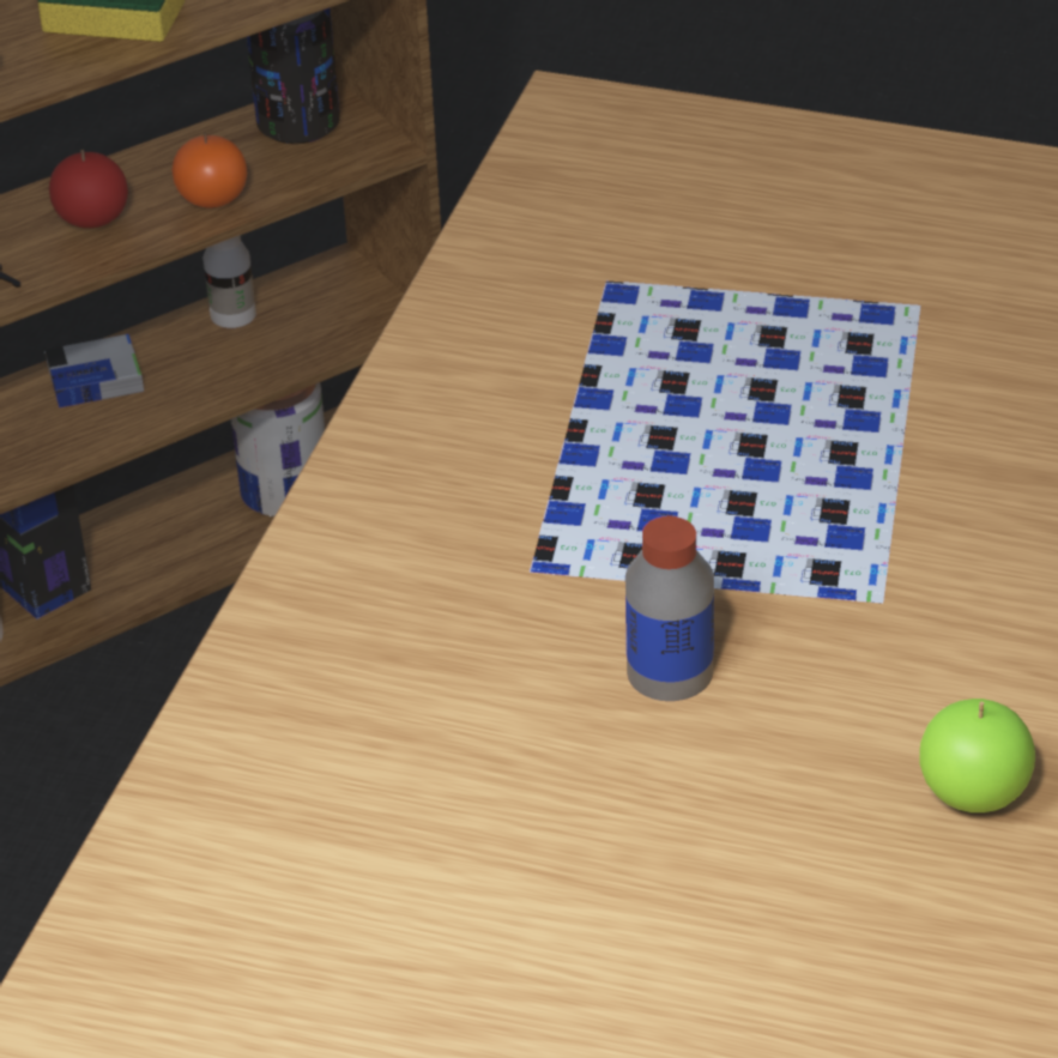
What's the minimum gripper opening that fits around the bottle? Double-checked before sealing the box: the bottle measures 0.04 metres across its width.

0.04 metres.

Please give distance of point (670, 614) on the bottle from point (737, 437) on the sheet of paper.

0.21 metres.

